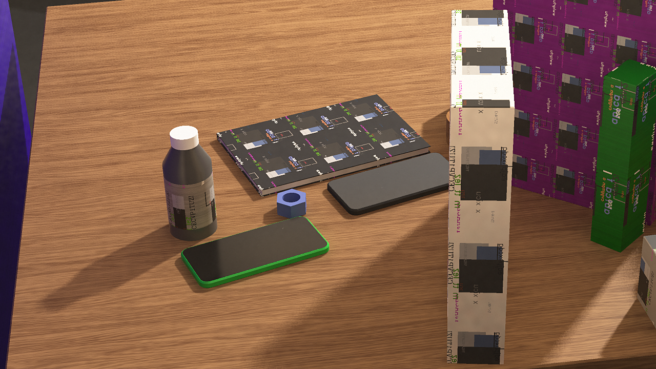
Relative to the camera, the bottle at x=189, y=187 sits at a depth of 1.46 metres.
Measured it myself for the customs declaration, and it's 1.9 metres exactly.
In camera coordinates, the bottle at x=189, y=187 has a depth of 1.9 metres.
